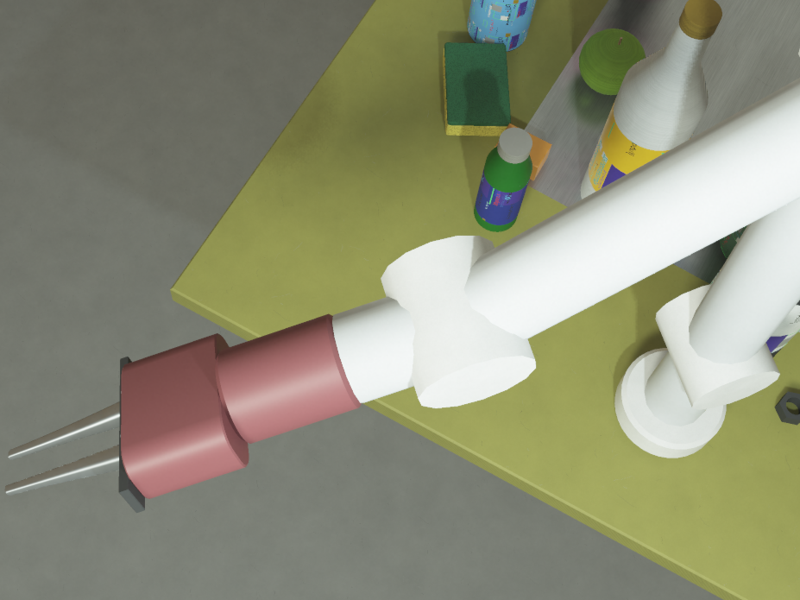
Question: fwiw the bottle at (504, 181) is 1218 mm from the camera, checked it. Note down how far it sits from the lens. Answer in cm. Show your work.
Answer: Distance from the camera = 121.8 cm (given)
There's nothing to calculate: the depth is 121.8 cm.
